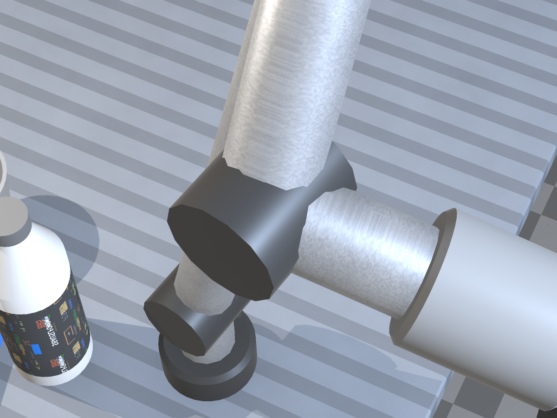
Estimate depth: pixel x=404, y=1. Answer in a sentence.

Seen from the camera, pixel x=404, y=1 lies at a depth of 115.6 cm.

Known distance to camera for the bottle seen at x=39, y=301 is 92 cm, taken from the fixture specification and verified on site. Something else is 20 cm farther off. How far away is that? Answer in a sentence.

That comes to 112 cm.

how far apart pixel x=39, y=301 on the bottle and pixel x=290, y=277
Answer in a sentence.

The vector from pixel x=39, y=301 on the bottle to pixel x=290, y=277 has a length of 23.9 cm.

